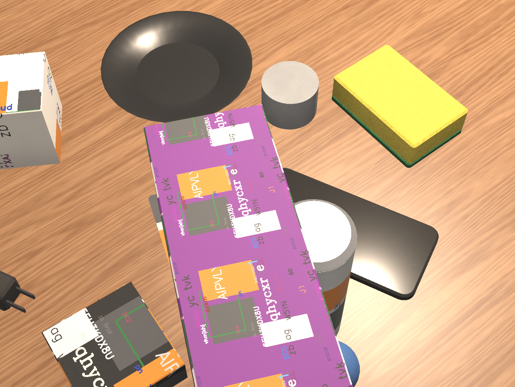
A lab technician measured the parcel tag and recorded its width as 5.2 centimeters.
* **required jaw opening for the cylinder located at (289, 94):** 4.9 centimeters
